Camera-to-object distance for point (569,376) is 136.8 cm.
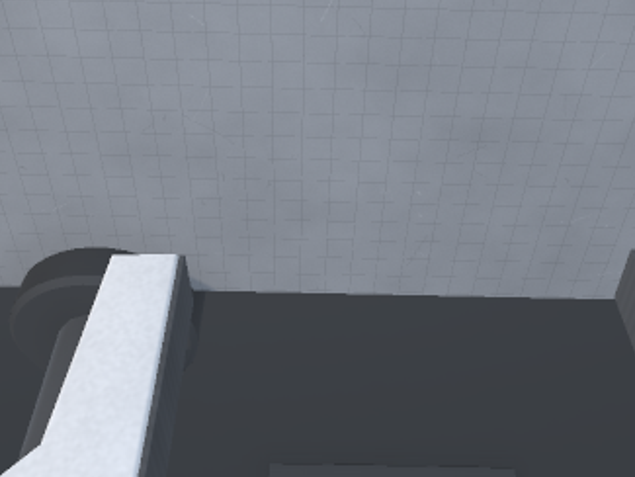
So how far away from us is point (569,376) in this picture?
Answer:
136.8 cm
